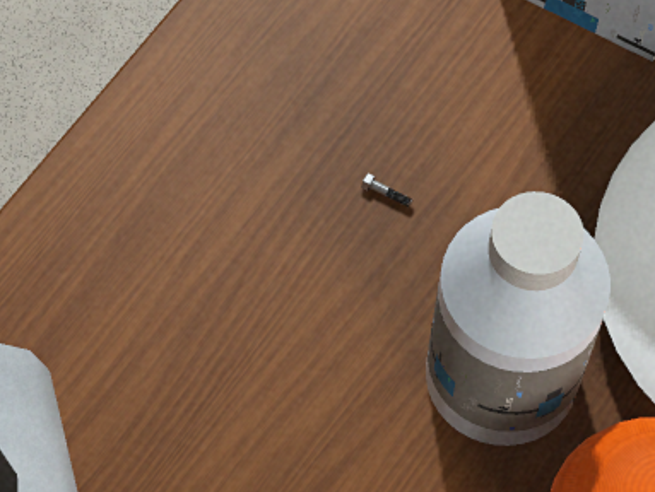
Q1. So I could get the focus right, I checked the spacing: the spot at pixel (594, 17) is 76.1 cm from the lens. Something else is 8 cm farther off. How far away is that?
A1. 84.1 cm

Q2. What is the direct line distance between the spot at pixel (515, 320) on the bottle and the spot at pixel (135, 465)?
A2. approximately 15.1 cm

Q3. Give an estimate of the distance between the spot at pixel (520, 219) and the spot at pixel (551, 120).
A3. approximately 15 cm

